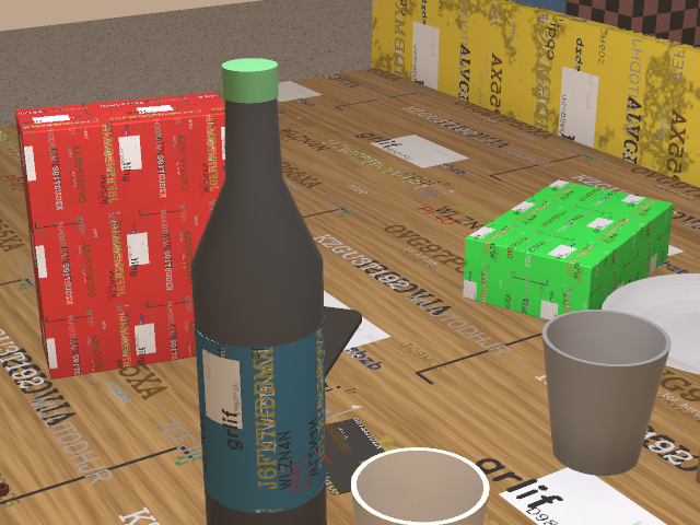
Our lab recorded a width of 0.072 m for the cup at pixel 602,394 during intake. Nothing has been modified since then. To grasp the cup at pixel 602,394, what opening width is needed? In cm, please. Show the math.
Real span = 7.2 cm (given)
There's nothing to calculate: the width is 7.2 cm.
